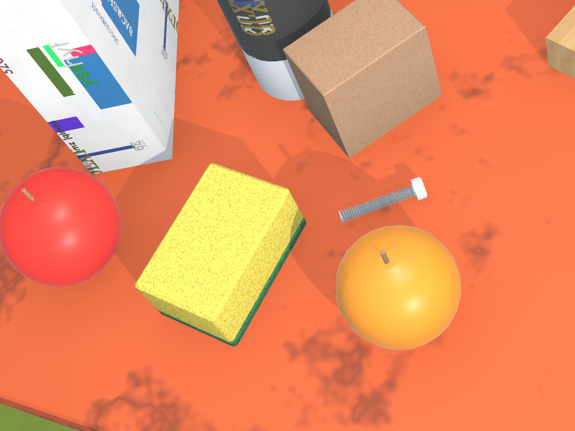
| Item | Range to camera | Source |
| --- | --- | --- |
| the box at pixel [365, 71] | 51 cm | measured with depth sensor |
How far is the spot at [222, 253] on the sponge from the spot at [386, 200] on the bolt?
~9.7 cm
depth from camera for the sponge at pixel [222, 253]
~50.5 cm
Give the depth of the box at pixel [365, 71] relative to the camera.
51 cm
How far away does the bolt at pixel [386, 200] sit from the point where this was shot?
~52.8 cm
